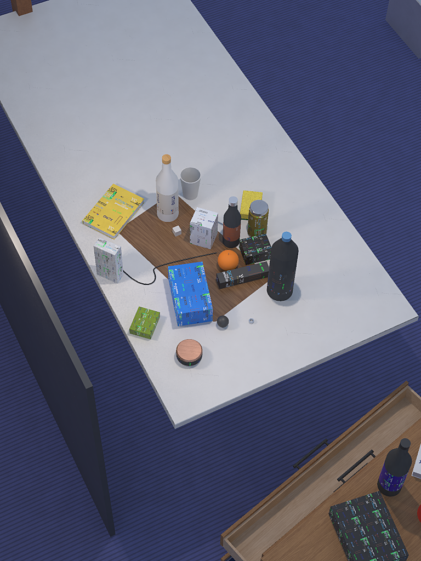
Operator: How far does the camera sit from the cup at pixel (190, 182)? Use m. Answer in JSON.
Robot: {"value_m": 3.75}
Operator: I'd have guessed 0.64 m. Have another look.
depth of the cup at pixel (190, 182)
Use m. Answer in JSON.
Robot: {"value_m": 3.75}
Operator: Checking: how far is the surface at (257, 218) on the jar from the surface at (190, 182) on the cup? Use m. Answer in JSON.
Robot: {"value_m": 0.28}
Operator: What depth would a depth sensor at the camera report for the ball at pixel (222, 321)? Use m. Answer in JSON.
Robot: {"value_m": 3.52}
